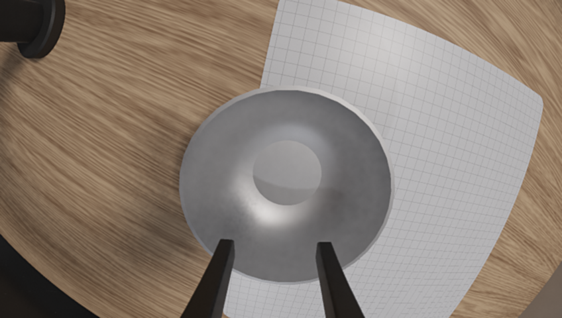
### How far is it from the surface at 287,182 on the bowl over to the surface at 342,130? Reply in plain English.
The distance from the surface at 287,182 on the bowl to the surface at 342,130 is 7.1 centimetres.

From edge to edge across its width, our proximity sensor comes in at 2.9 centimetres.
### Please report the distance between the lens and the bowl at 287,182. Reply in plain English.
The z-distance from the camera to the bowl at 287,182 is 23.8 centimetres.

